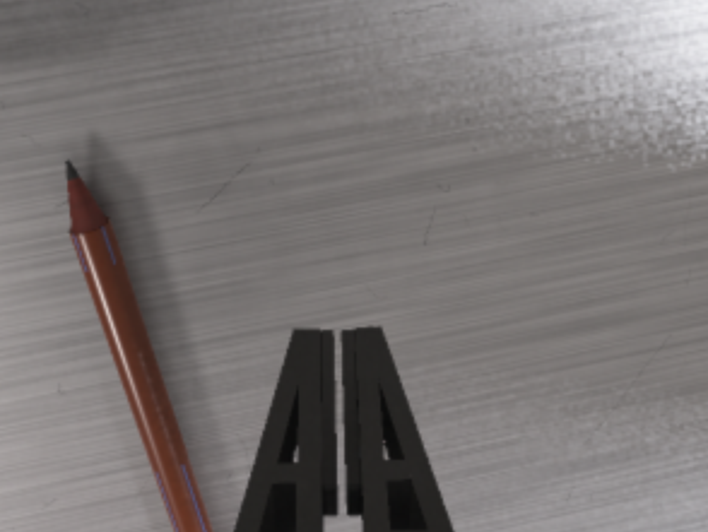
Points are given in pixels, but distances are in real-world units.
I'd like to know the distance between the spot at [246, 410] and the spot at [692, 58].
11.1 centimetres.
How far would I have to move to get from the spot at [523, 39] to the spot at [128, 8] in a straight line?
7.1 centimetres.
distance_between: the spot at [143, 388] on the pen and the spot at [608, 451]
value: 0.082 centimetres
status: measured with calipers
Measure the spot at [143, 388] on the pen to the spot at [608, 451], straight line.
0.082 centimetres can't be right. It looks like about 10.3 centimetres.
